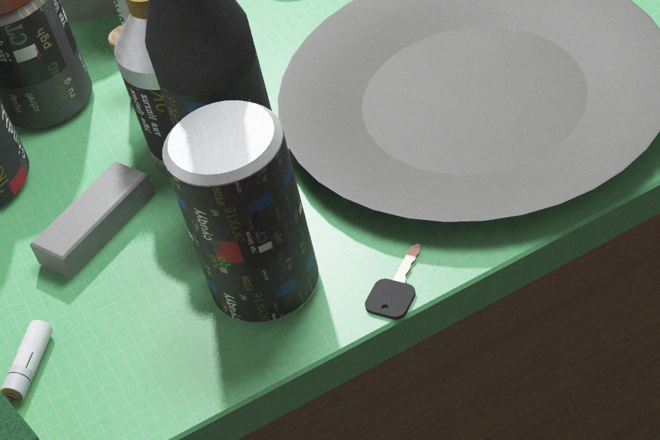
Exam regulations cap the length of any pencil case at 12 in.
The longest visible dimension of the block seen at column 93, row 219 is 3.4 in.
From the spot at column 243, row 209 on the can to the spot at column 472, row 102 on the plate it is 9.2 in.
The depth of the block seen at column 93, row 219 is 29.2 in.
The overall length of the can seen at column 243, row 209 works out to 5.2 in.
